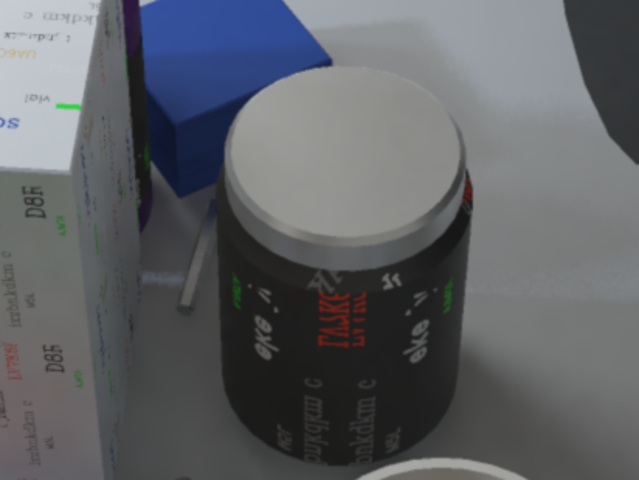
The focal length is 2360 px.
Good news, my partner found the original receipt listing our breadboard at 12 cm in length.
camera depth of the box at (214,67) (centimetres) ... 82.6
